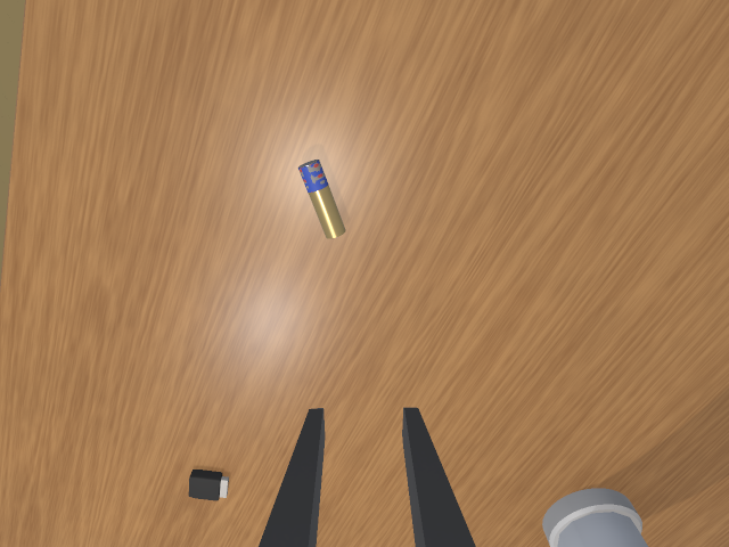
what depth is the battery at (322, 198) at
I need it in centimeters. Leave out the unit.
26.7
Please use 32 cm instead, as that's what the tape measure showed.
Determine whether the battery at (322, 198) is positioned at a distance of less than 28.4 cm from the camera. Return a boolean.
False
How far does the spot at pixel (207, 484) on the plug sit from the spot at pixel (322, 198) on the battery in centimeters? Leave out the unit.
35.1
